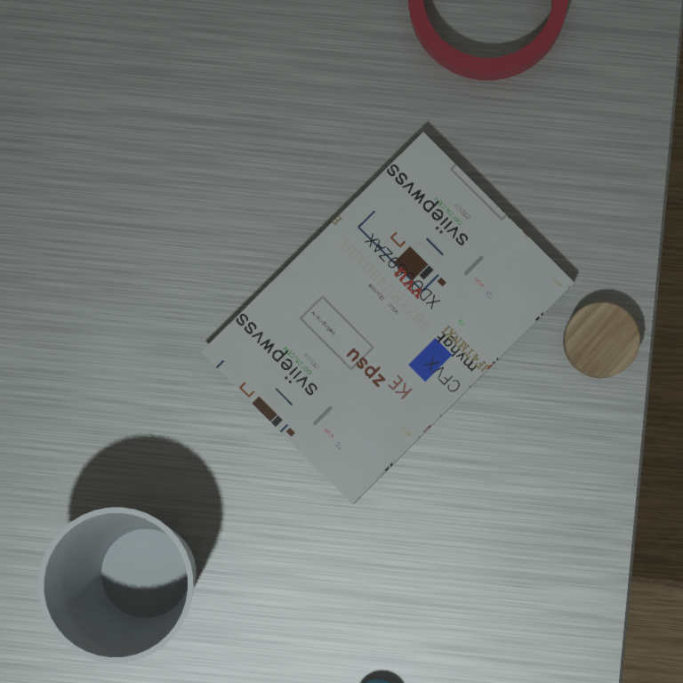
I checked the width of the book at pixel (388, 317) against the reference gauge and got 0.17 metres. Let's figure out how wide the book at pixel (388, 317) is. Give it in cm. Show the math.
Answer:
Real size = 17.0 cm (from the question)
There's nothing to calculate: the width is 17.0 cm.
